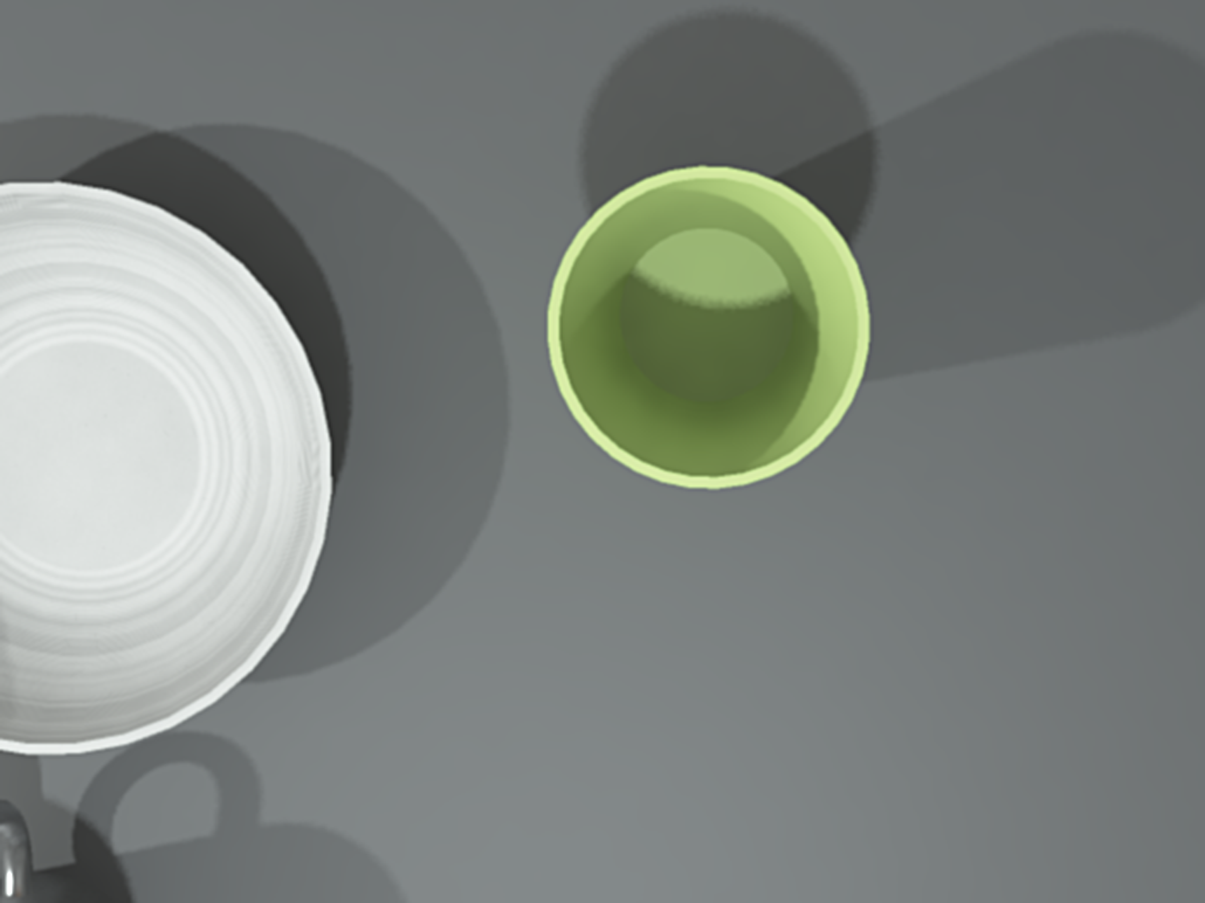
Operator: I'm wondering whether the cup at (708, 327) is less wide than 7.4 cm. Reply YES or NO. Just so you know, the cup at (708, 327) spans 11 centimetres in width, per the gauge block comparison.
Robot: NO
